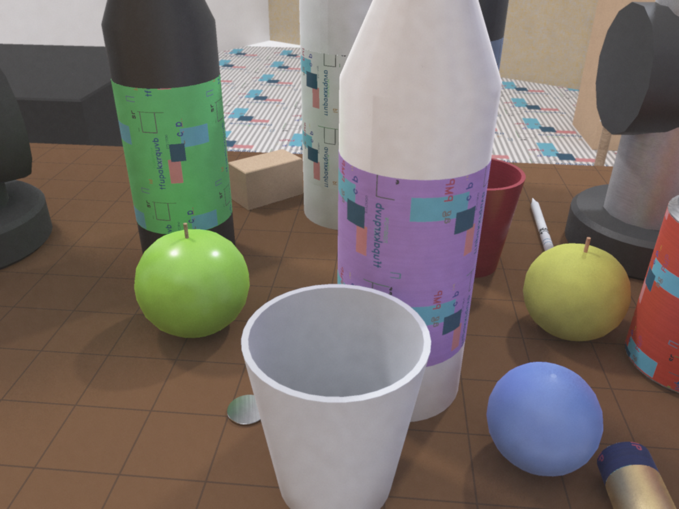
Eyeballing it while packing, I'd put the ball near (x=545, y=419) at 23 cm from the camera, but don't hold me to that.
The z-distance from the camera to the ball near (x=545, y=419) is 28.3 cm.
